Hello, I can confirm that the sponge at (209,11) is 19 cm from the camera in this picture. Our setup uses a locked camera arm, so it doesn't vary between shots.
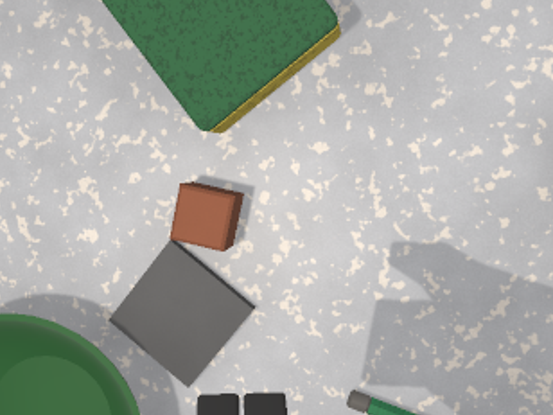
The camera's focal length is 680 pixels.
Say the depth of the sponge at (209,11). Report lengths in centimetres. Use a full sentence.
The camera depth at the sponge at (209,11) is 19 centimeters.
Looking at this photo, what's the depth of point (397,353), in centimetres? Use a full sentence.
Point (397,353) is at a depth of 21.3 centimeters.
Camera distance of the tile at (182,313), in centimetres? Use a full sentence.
The tile at (182,313) has a depth from the camera of 21.7 centimeters.
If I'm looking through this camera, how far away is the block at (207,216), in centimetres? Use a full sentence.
In camera coordinates, the block at (207,216) has a depth of 20 centimeters.
